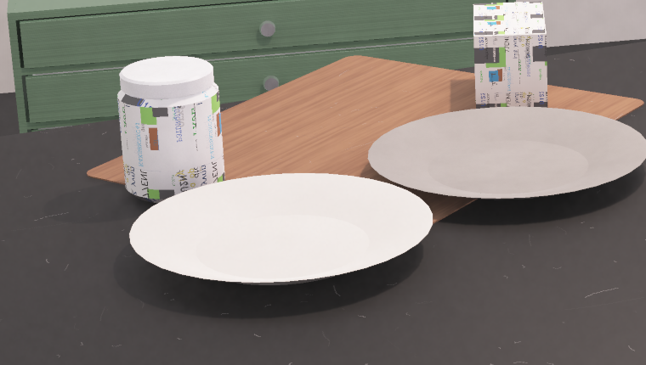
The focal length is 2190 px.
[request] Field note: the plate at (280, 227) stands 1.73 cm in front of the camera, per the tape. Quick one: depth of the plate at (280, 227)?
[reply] Roughly 1.73 metres. The 1.73 cm figure must have the wrong number or unit.
